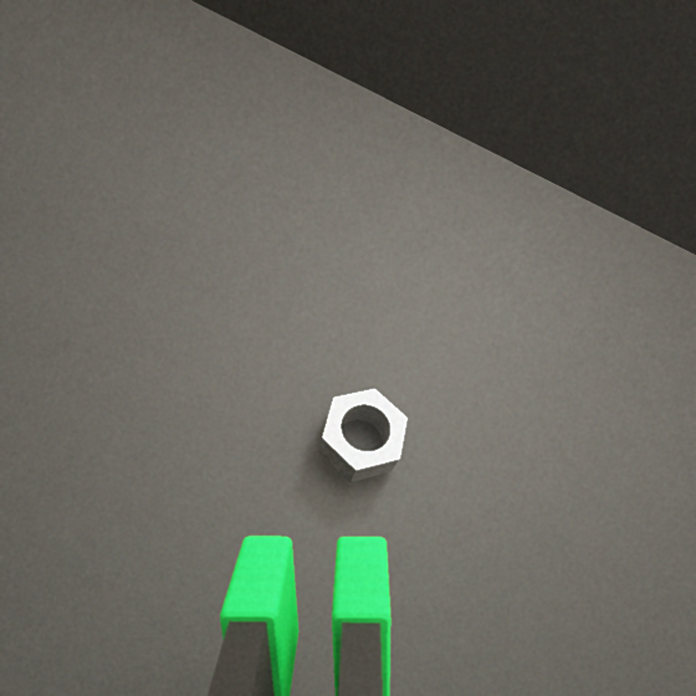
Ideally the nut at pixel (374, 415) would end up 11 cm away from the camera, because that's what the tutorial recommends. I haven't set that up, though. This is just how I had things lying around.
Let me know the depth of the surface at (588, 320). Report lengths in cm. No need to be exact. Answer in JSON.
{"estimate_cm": 22}
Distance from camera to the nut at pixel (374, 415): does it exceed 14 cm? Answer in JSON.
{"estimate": true}
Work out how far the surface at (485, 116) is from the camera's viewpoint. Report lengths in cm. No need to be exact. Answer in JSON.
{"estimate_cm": 60}
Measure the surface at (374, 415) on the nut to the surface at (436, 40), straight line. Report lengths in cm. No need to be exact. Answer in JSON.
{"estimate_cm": 55}
